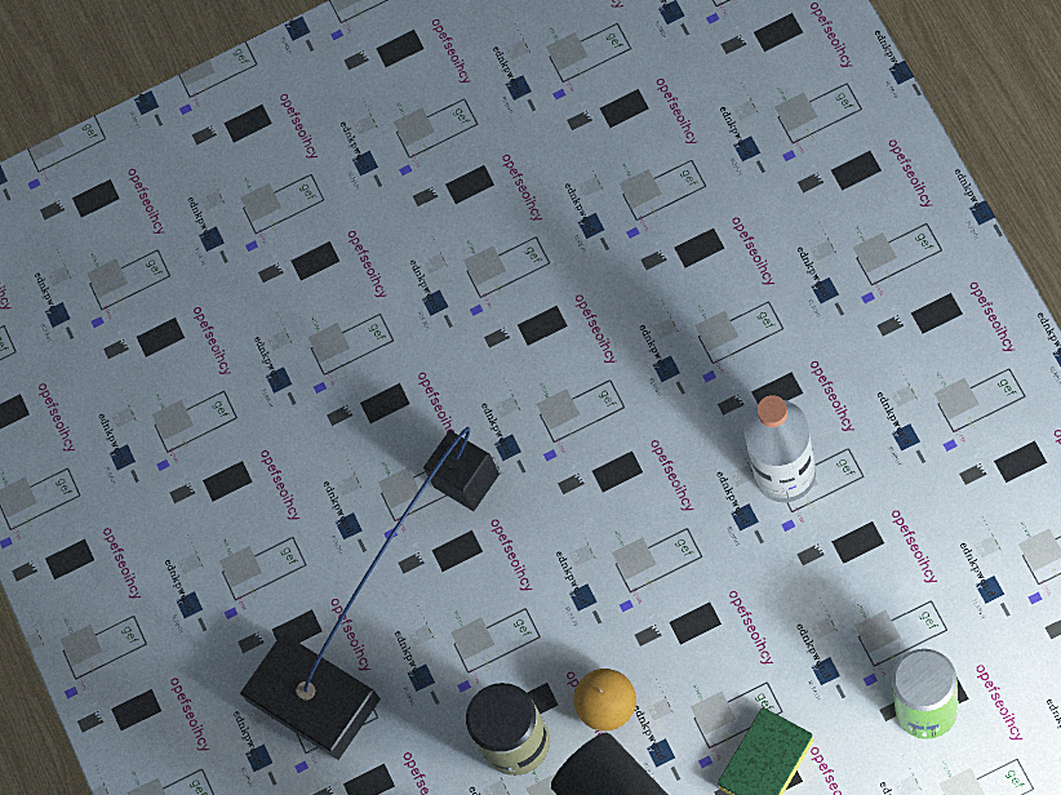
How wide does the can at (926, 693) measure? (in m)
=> 0.06 m
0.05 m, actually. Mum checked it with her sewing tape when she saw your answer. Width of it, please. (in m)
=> 0.05 m
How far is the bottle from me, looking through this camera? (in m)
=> 2.45 m
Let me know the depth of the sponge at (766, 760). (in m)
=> 2.47 m
